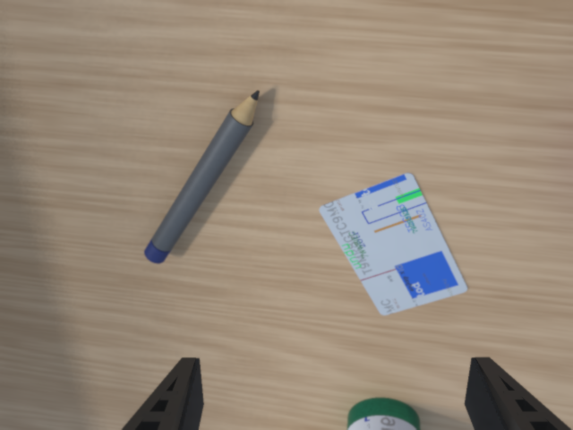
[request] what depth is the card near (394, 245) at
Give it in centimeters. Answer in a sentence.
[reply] The range from the camera to the card near (394, 245) is 30.8 cm.
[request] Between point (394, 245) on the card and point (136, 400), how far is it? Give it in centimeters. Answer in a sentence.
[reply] A straight line from point (394, 245) on the card to point (136, 400) would be 24.3 cm long.
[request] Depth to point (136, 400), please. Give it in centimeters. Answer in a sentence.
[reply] Seen from the camera, point (136, 400) lies at a depth of 42.1 cm.
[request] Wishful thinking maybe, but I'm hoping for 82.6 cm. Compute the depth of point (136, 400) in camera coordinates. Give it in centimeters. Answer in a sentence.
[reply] The distance between the lens and point (136, 400) is 42.1 cm.
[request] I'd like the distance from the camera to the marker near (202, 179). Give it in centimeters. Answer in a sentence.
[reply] The distance from the camera to the marker near (202, 179) is 28.7 cm.
